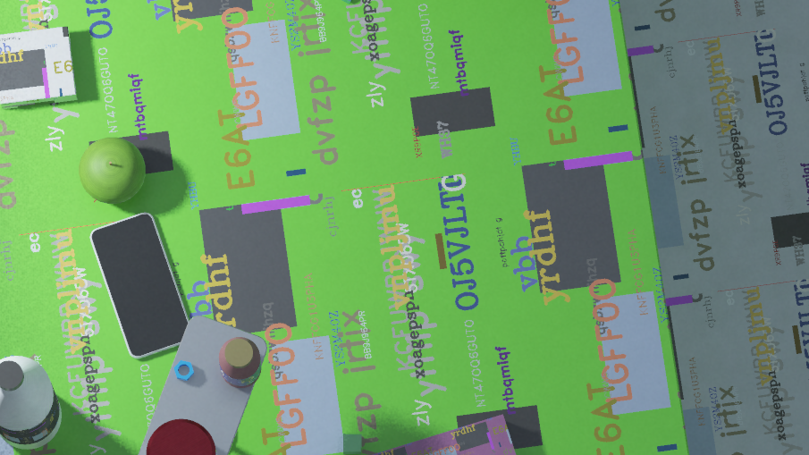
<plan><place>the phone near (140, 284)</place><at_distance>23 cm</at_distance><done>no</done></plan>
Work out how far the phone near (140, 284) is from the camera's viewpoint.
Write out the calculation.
Real span: about 7.4 cm
Edge pixels: (110, 296), (173, 274)
Apparent span = sqrt((173 - 110)^2 + (296 - 274)^2) = 67 px
Focal length: about 4760 px
Depth = focal length * real span / apparent span = 4760 * 7.4 / 67 = 525.7 cm
